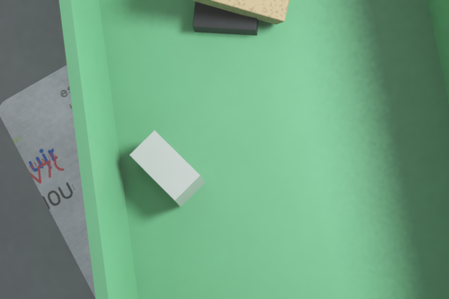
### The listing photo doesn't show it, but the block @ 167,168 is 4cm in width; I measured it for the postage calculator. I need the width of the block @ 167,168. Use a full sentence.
The width of the block @ 167,168 is 4cm.

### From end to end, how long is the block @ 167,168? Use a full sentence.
The longest visible dimension of the block @ 167,168 is 8cm.

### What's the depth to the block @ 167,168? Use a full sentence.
The camera is separated from the block @ 167,168 by 125cm.

